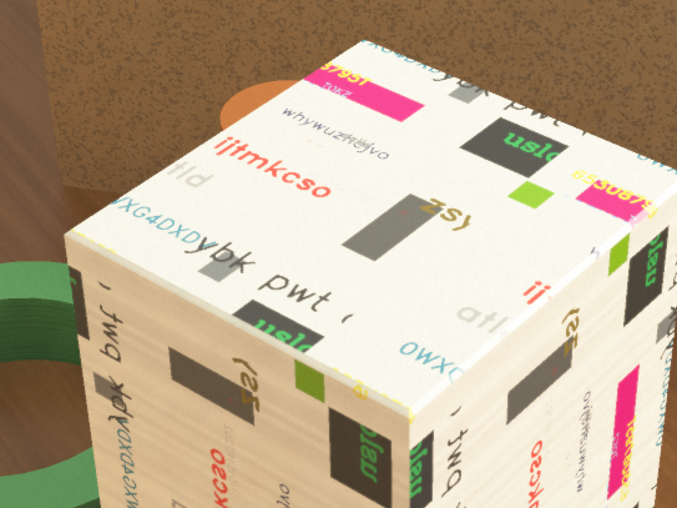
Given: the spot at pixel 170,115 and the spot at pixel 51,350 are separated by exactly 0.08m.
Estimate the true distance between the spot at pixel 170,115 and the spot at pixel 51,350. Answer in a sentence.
No need to estimate: it's 0.08m.

